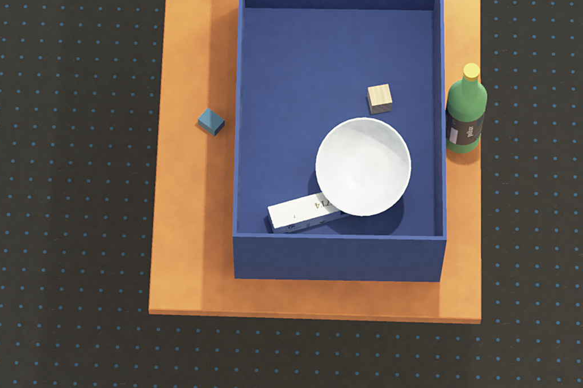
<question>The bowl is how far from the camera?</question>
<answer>15.8 ft</answer>
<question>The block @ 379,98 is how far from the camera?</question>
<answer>16.1 ft</answer>
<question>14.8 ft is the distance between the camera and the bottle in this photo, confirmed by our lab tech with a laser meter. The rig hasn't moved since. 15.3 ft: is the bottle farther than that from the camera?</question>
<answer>no</answer>
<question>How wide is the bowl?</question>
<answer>0.6 ft</answer>
